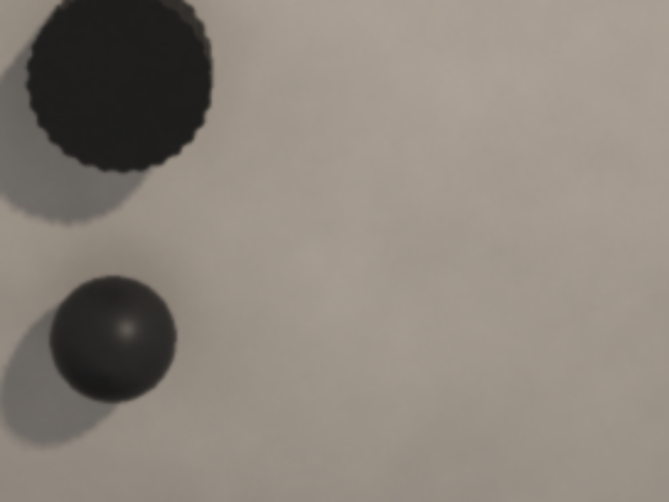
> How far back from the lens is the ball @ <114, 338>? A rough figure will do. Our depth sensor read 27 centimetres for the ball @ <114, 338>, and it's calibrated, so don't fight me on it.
That's given as 27 centimetres.
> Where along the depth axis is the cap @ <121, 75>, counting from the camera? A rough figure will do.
The depth is 25 centimetres.
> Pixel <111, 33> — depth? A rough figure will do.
It's 25 centimetres away.
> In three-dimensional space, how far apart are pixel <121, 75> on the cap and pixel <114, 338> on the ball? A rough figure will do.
Straight line: 7 centimetres.
